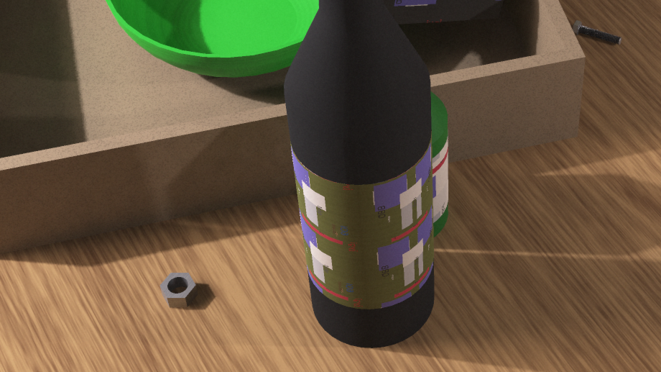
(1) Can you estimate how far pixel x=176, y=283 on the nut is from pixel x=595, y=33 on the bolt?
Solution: 13.9 inches
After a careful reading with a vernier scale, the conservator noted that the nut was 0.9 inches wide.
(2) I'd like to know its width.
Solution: 0.9 inches
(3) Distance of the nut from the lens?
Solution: 35.9 inches
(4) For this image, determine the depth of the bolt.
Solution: 41.7 inches
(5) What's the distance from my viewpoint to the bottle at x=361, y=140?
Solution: 28.9 inches
